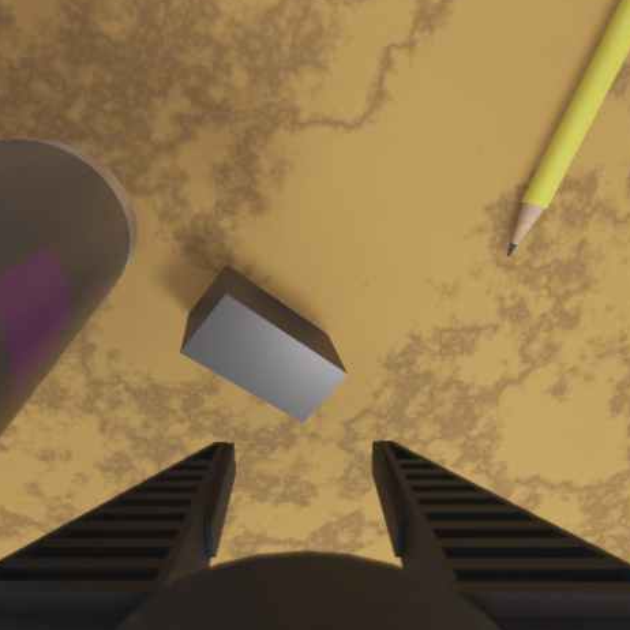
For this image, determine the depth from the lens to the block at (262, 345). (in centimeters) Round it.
approx. 17 centimetres
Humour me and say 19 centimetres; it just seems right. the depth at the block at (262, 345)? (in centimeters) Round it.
approx. 17 centimetres
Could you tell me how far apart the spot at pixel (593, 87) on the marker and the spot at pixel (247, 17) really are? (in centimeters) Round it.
approx. 15 centimetres
